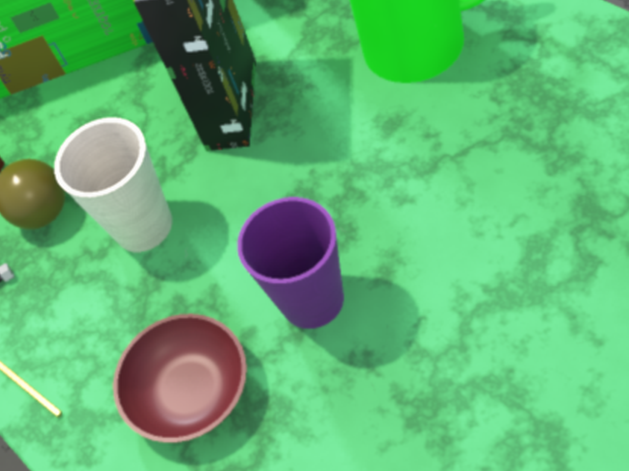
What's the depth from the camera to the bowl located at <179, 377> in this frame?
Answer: approx. 28.5 inches
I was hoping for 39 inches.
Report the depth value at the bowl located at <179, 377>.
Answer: approx. 28.5 inches
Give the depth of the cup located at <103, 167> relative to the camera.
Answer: approx. 30.8 inches
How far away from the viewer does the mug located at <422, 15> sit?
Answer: approx. 29.3 inches
